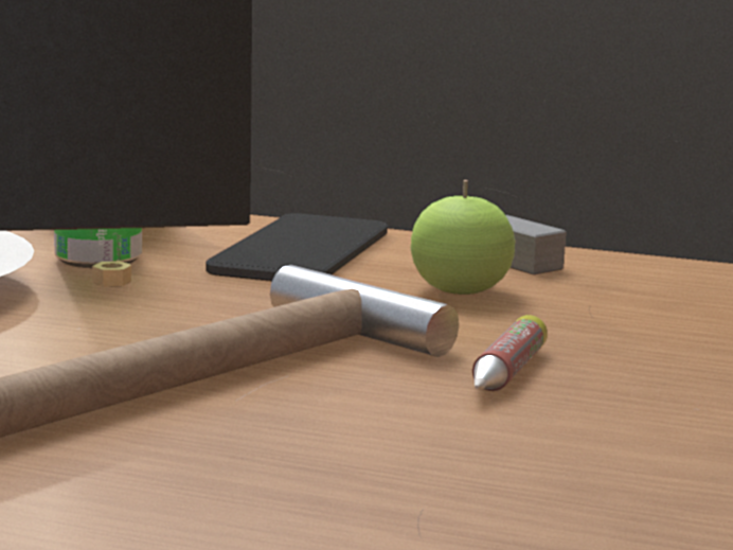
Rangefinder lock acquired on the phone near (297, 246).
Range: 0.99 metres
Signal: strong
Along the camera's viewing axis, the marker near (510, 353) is 0.75 metres out.
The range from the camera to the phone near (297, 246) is 0.99 metres.
